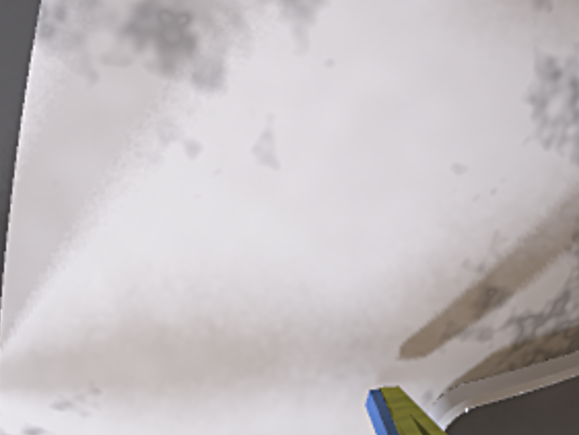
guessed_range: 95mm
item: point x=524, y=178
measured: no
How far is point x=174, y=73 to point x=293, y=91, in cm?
1.9
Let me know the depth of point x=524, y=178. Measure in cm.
10.6
